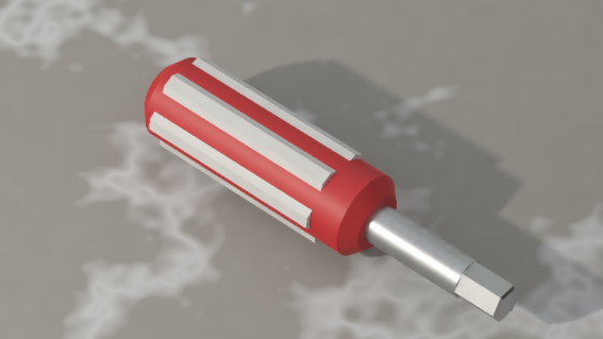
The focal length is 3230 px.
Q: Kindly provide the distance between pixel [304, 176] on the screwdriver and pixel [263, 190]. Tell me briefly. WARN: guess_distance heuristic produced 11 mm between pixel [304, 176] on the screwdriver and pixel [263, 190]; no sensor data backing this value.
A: I get 10 mm.
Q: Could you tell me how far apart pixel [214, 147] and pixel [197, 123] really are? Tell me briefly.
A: About 6 mm.
